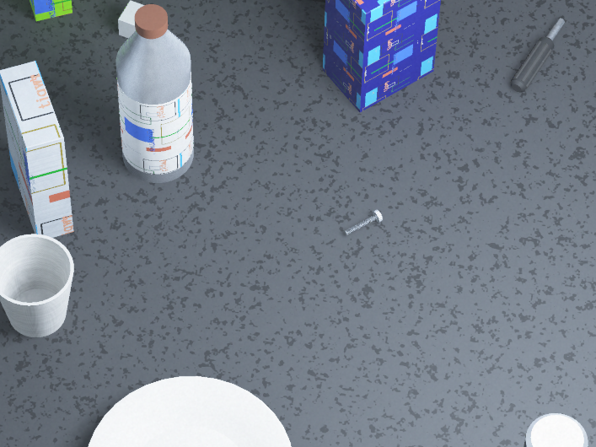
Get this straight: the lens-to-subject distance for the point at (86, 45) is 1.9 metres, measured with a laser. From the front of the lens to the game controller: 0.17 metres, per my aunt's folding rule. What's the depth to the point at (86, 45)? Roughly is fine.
The camera is 1.9 metres from the point at (86, 45).

